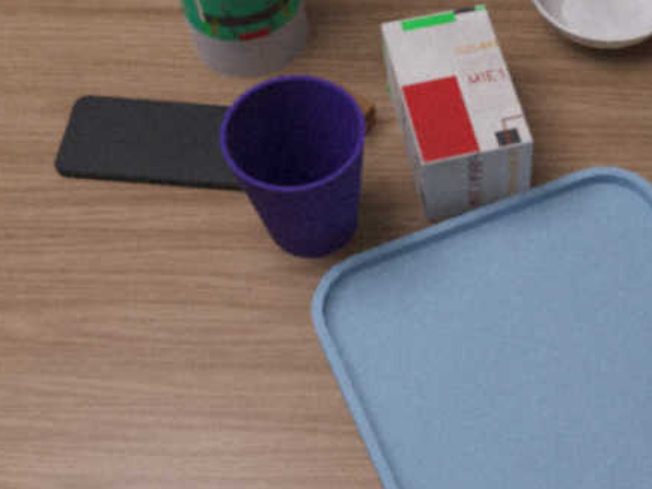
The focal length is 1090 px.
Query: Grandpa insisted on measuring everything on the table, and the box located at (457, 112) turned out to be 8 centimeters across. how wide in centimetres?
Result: 8
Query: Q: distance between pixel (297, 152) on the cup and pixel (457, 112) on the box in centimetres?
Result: 11.5
